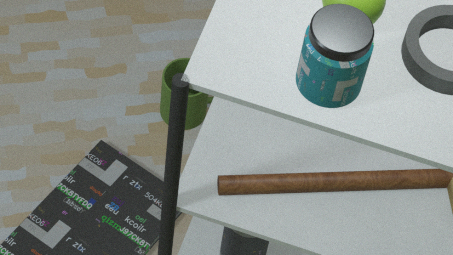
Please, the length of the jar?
0.11 m.
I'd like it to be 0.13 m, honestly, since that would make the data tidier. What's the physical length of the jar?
0.11 m.
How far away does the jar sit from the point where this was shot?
1.22 m.
